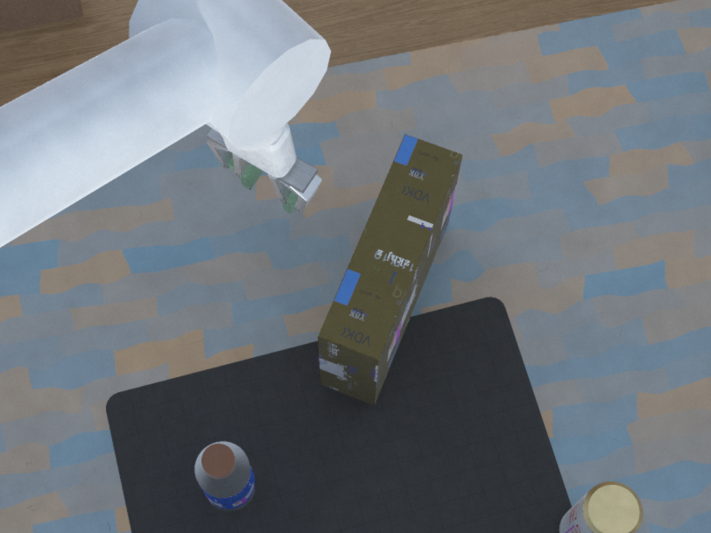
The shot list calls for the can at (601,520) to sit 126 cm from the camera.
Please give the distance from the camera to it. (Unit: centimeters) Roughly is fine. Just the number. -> 107
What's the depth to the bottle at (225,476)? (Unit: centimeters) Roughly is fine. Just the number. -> 110
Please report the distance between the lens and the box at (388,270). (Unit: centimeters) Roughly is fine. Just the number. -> 112
